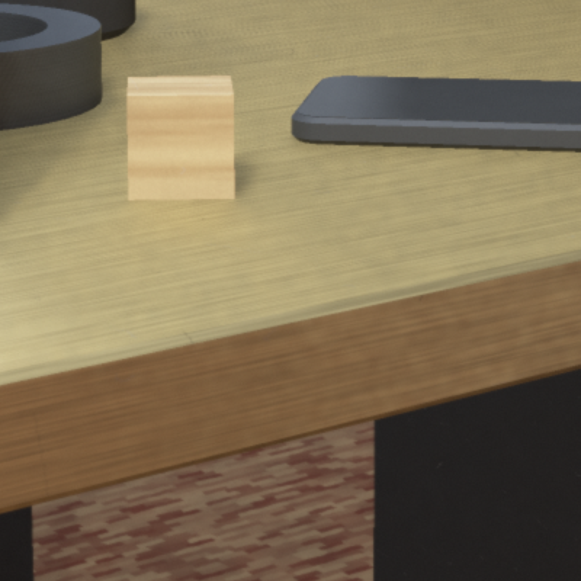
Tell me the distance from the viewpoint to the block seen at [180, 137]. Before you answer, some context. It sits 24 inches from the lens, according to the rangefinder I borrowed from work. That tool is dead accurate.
24 inches
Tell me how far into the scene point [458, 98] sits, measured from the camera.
27.7 inches
